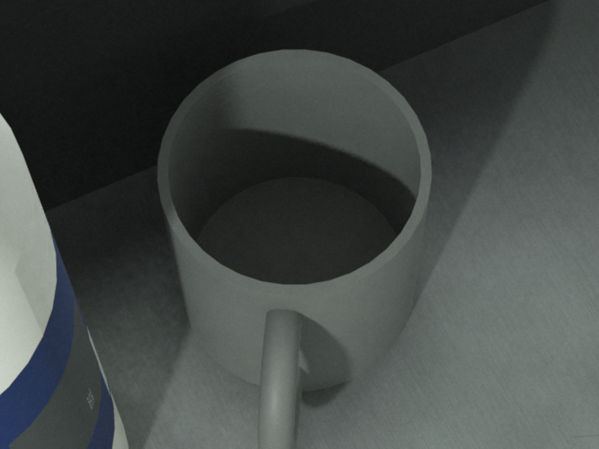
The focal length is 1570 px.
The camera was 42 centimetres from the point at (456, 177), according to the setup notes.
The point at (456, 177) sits 42 centimetres from the camera.
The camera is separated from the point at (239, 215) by 41 centimetres.
